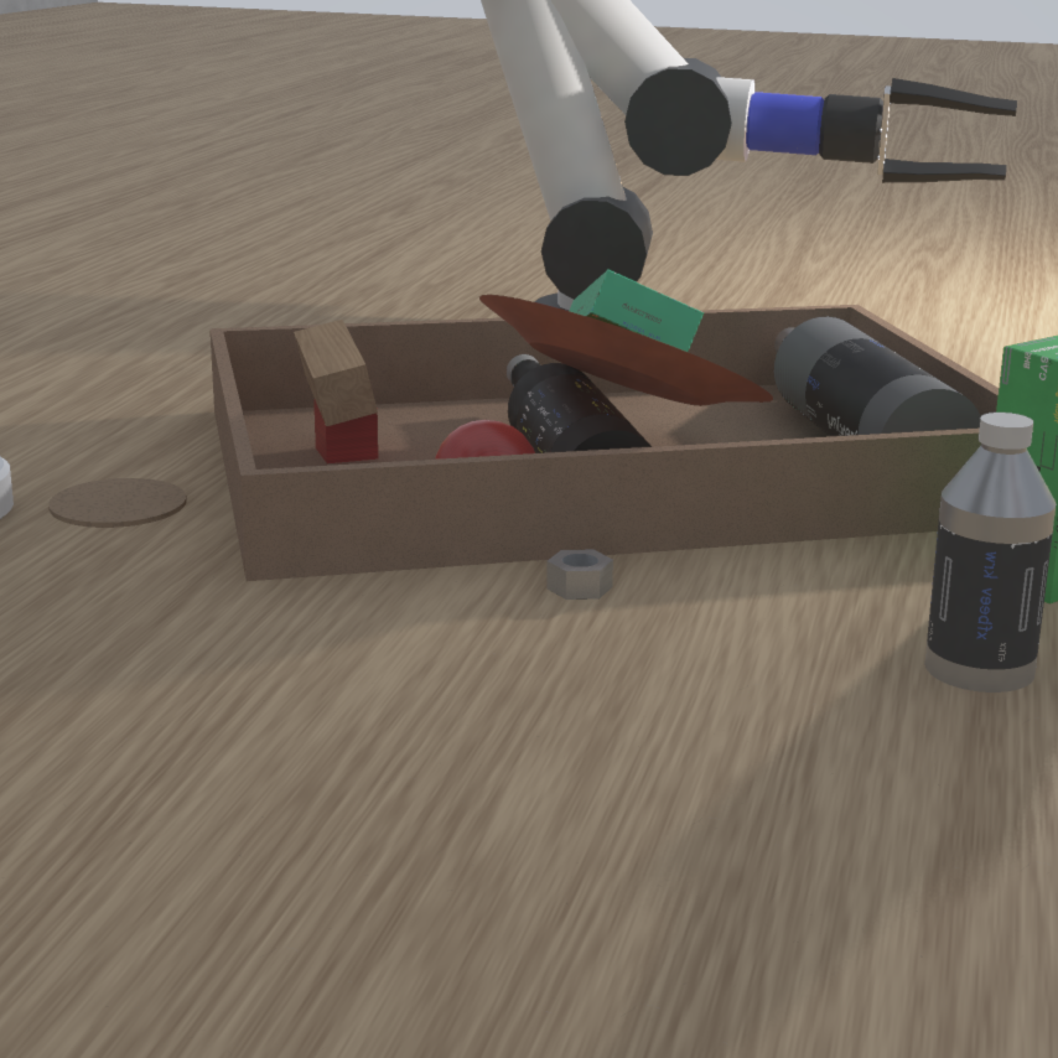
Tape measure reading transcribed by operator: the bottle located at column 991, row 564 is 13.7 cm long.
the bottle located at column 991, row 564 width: 5.3 cm
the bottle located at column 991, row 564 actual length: 13.7 cm
